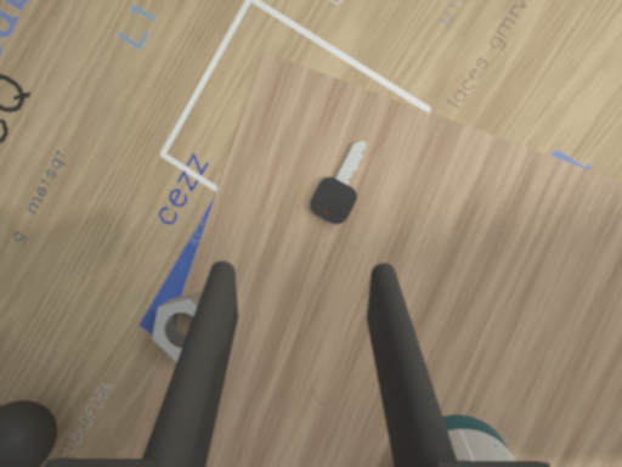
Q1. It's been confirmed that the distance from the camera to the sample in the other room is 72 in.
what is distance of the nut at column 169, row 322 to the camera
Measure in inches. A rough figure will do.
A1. 10 in from the camera.

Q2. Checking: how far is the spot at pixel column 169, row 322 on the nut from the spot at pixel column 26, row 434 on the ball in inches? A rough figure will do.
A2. They're about 4 in apart.

